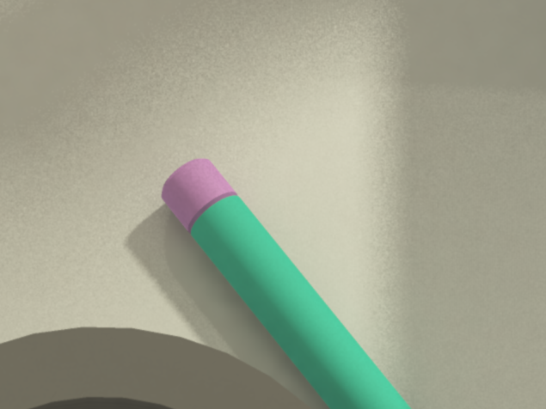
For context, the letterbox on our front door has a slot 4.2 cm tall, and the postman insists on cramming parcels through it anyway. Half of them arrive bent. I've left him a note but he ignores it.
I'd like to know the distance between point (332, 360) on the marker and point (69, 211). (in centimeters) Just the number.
6.5
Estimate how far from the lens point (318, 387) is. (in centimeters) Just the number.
72.2
